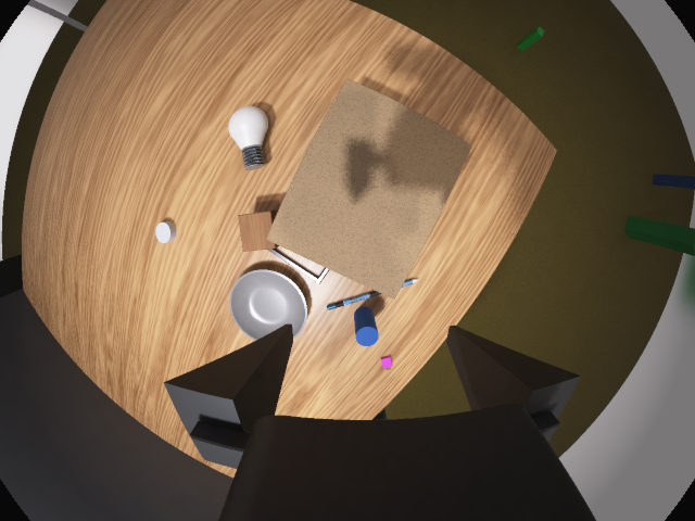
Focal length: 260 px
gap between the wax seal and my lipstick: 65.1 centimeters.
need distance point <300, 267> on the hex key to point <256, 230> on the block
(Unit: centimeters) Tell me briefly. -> From point <300, 267> on the hex key to point <256, 230> on the block it is 8.2 cm.
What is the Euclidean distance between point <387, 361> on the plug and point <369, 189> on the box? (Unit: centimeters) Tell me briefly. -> From point <387, 361> on the plug to point <369, 189> on the box it is 26.3 cm.
